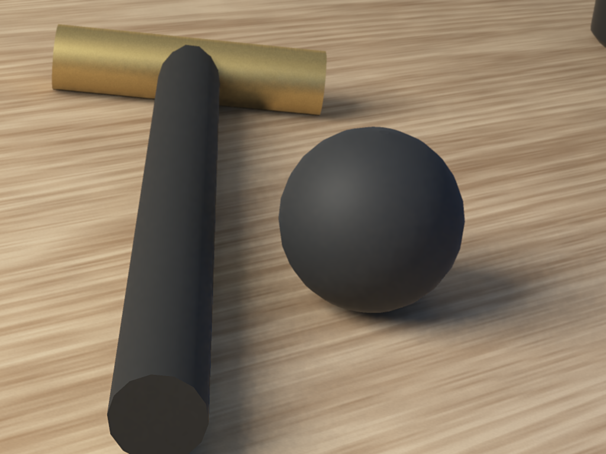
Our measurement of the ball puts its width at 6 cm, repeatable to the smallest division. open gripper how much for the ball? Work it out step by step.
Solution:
Physical size ~ 6.0 cm (given)
There's nothing to calculate: the width is 6.0 cm.
